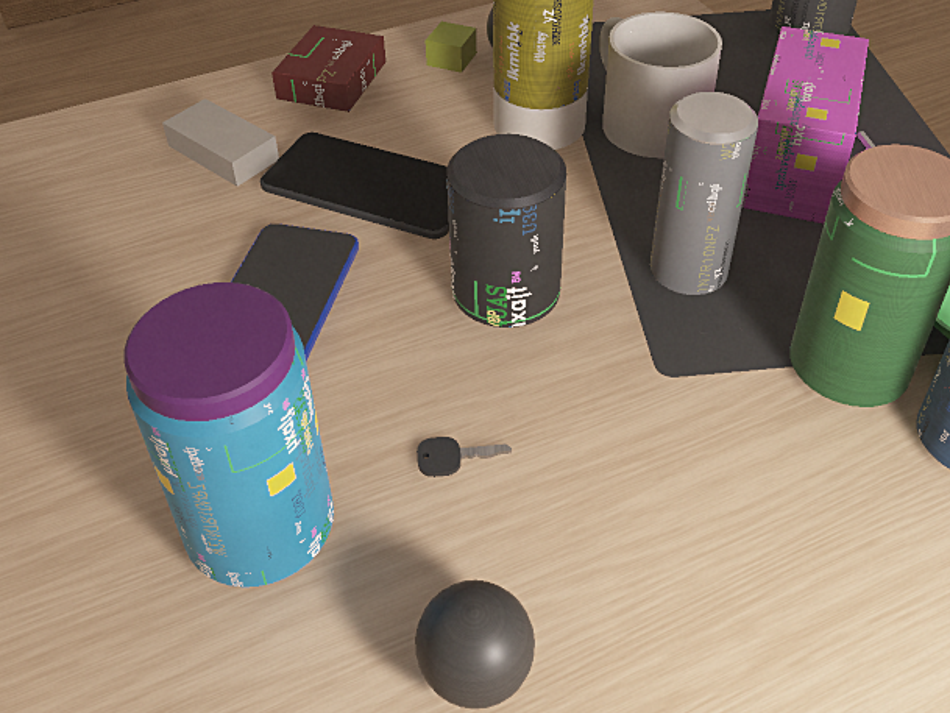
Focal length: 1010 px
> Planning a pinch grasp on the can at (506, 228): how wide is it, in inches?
My estimate is 2.7 inches.
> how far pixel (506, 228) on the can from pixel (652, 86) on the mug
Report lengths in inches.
It comes to 8.7 inches.
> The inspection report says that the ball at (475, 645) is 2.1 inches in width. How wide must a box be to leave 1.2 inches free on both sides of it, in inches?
That comes to 4.5 inches.
